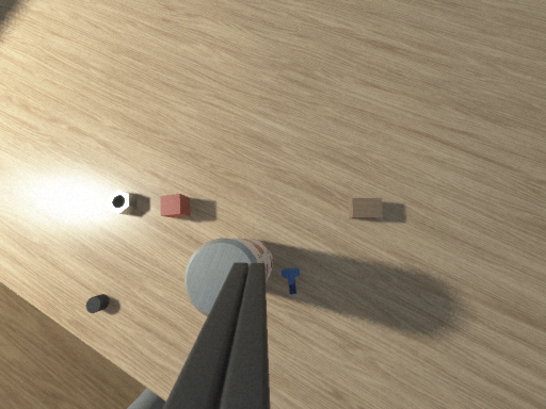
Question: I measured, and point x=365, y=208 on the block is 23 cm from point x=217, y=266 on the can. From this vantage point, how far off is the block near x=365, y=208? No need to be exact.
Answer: 31 cm.

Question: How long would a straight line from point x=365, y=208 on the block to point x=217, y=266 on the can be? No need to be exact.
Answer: 23 cm.

